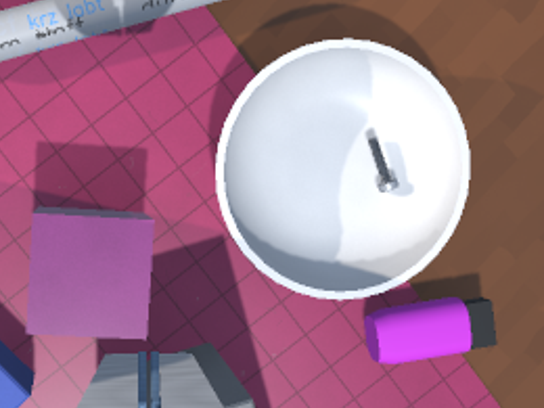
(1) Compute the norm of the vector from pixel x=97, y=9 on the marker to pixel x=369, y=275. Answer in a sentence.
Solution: Pixel x=97, y=9 on the marker and pixel x=369, y=275 are 14.2 cm apart.
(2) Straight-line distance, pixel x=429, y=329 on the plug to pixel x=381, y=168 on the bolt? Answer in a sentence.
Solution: Pixel x=429, y=329 on the plug and pixel x=381, y=168 on the bolt are 6.5 cm apart.
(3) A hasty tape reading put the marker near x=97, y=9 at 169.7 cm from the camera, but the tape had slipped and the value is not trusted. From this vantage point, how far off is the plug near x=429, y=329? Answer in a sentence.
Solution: The plug near x=429, y=329 is at a depth of 31.3 cm.
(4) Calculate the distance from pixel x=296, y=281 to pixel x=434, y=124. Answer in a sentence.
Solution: Between pixel x=296, y=281 and pixel x=434, y=124, the distance is 8 cm.
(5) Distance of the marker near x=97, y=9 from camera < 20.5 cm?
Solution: no
